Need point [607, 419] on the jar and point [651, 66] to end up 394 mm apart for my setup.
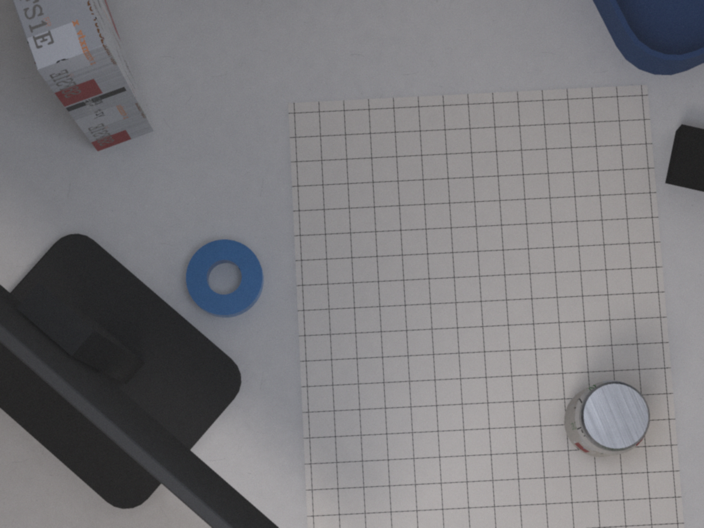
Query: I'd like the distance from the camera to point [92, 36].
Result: 1169 mm.
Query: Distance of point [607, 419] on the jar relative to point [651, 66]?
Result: 345 mm.
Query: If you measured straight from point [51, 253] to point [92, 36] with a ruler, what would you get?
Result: 304 mm.
